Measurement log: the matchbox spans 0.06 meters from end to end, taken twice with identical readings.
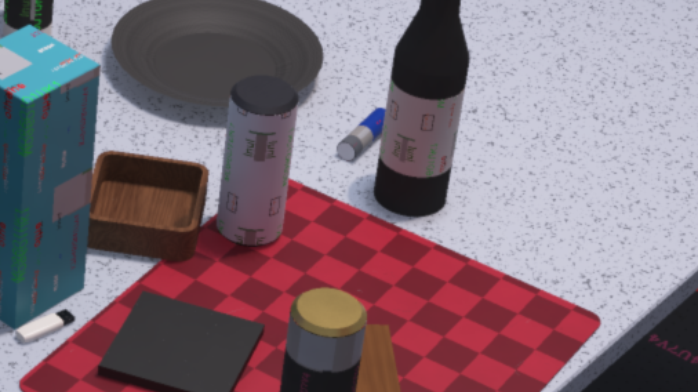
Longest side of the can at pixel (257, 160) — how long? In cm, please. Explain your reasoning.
Depth: about 206.6 cm
Edges: (245, 246), (267, 76)
Size in pixels = sqrt((267 - 245)^2 + (246 - 76)^2) = 171 px
Focal length: about 2640 px
True size = depth * size in pixels / focal length = 206.6 * 171 / 2640 = 13.4 cm
